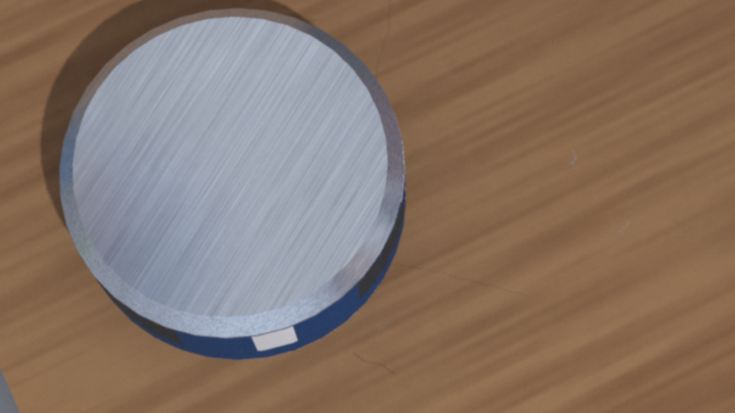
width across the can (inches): 3.3
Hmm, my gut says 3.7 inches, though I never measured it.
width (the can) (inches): 3.3
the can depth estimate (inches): 16.6
